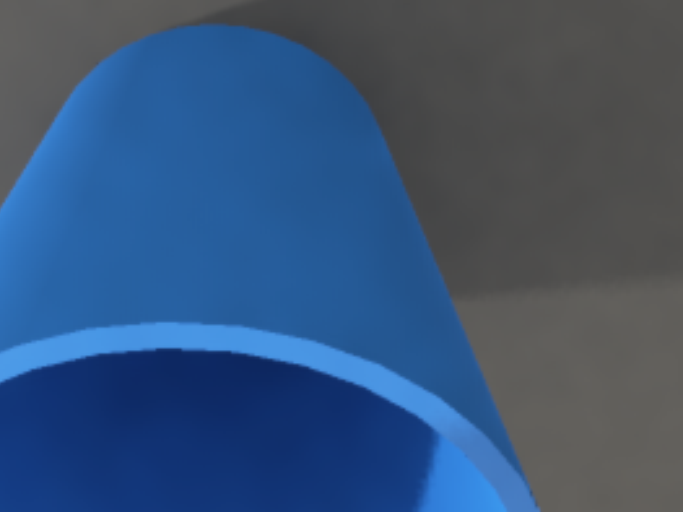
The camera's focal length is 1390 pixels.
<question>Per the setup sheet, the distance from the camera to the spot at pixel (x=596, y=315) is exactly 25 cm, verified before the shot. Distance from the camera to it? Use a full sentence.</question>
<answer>The distance between the lens and the spot at pixel (x=596, y=315) is 25 cm.</answer>
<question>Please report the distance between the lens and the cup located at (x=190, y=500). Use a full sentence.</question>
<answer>Seen from the camera, the cup located at (x=190, y=500) lies at a depth of 21 cm.</answer>
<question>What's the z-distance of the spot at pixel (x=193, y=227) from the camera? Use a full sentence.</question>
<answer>Seen from the camera, the spot at pixel (x=193, y=227) lies at a depth of 15 cm.</answer>
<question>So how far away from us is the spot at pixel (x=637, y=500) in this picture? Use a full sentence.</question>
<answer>The range from the camera to the spot at pixel (x=637, y=500) is 28 cm.</answer>
